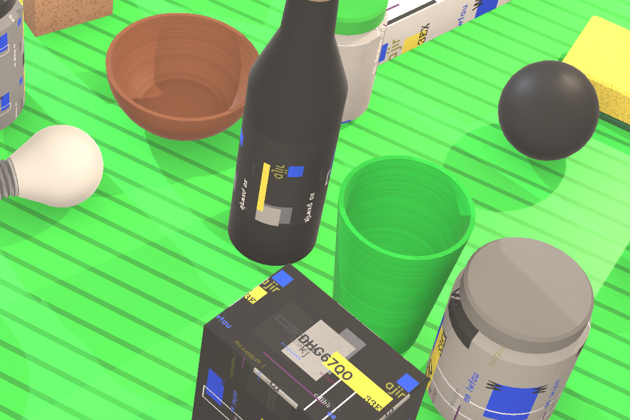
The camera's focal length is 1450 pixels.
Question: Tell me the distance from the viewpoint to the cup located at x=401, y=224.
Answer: 907 mm

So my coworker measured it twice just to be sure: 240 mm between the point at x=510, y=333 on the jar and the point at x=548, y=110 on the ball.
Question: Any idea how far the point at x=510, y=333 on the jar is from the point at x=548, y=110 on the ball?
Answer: 240 mm

